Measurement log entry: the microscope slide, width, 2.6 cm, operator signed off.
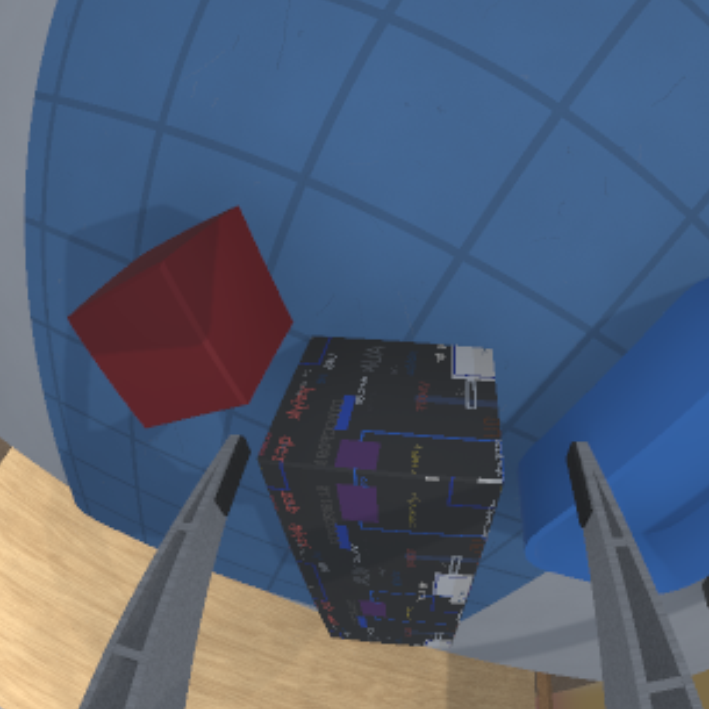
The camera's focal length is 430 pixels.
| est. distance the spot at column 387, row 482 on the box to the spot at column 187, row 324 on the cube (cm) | 6.5 |
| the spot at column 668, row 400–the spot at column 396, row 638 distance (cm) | 16.6 |
